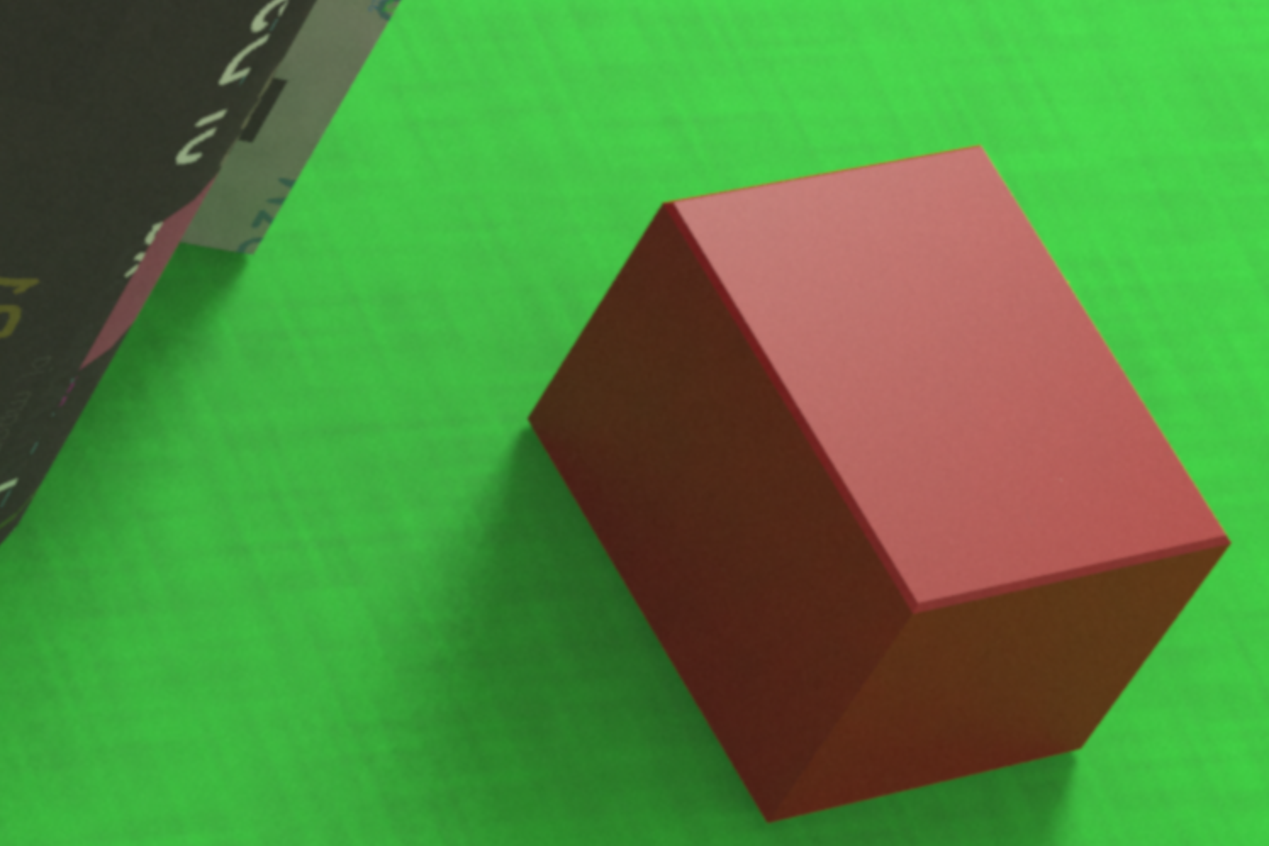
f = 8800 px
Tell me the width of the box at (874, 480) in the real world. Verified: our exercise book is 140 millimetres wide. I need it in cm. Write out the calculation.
Distance ≈ 104.5 cm
Opposite edges: (641, 612), (1102, 338)
Size in the image = √((1102 − 641)² + (612 − 338)²) = 536 px
Actual size = distance × size in the image / focal length = 104.5 × 536 / 8800 = 6.4 cm
